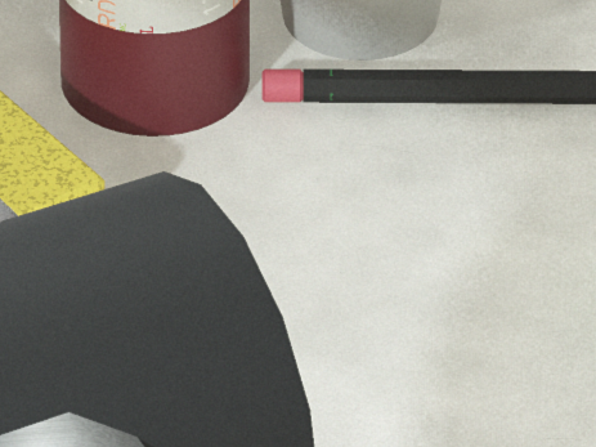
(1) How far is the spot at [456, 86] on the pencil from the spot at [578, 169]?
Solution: Estimated: 5 cm.
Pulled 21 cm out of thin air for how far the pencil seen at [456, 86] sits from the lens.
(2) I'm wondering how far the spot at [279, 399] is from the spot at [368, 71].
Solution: My estimate is 48 cm.
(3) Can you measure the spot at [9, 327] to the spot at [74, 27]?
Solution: 47 cm or so.
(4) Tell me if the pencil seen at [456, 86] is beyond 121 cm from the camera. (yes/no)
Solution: yes
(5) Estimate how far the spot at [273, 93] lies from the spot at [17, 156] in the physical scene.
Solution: I'd say 10 cm.
